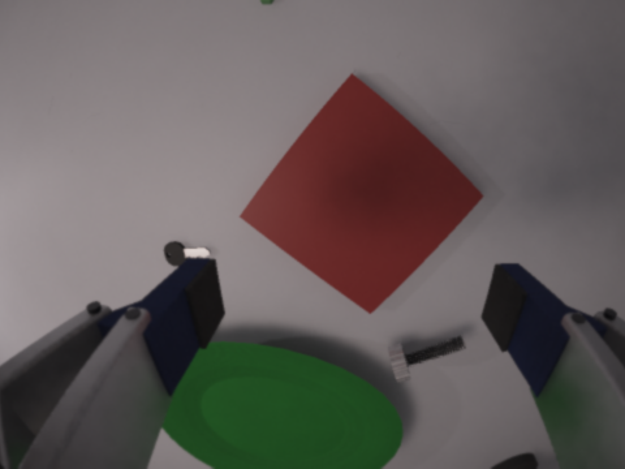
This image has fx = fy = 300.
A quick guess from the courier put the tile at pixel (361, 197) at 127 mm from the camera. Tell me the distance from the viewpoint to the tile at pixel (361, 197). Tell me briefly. It's about 173 mm away.
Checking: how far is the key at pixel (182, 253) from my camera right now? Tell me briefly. It's 200 mm away.
